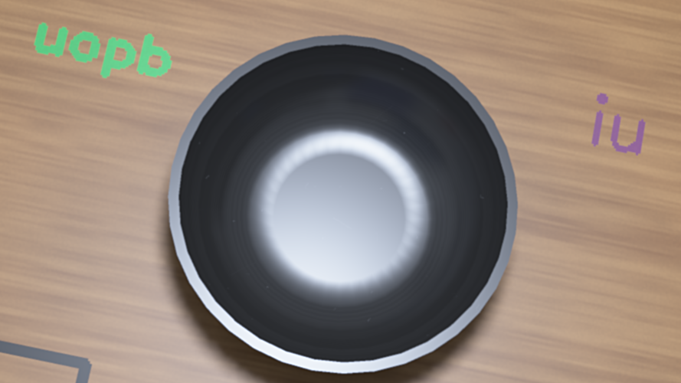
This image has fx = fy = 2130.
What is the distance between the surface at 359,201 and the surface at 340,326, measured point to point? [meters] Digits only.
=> 0.04
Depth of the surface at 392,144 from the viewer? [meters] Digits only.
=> 0.658
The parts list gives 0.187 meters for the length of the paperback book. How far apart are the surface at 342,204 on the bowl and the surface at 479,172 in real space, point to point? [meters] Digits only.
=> 0.043
